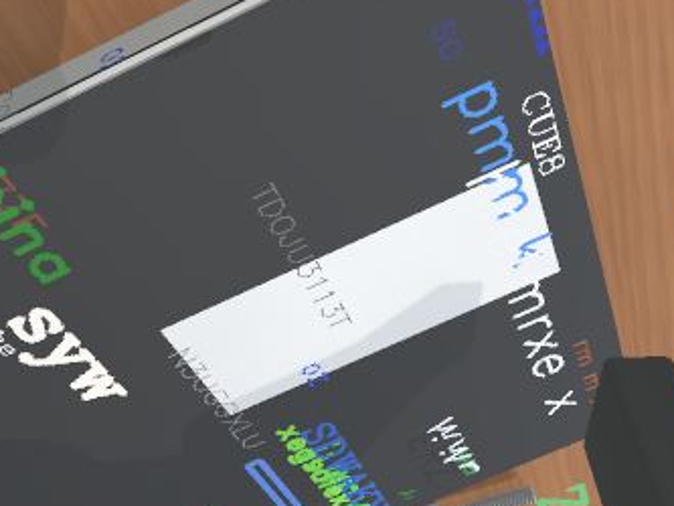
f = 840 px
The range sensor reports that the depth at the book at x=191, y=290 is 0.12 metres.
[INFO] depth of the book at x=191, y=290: 0.12 metres.
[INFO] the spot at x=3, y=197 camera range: 0.105 metres.
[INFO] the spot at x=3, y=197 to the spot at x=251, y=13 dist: 0.038 metres.
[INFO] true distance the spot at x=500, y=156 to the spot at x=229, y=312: 0.045 metres.
